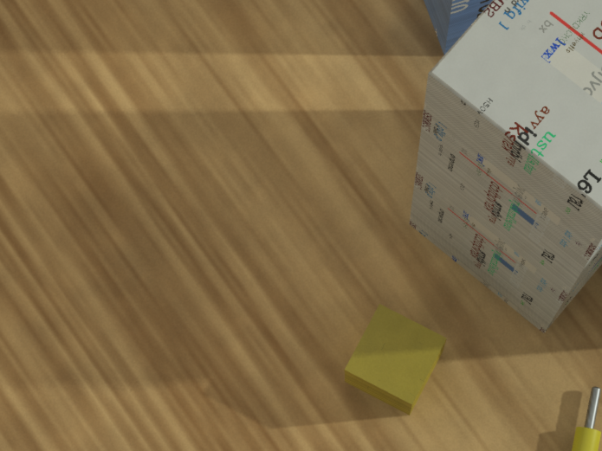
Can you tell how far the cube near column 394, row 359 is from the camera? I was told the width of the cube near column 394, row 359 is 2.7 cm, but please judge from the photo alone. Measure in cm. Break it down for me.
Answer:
Actual size: about 3.1 cm
Opposite edges: (360, 341), (429, 377)
Size in the image = sqrt((429 - 360)^2 + (377 - 341)^2) = 78 px
Focal length: about 1570 px
Distance = focal length * actual size / size in the image = 1570 * 3.1 / 78 = 62.4 cm
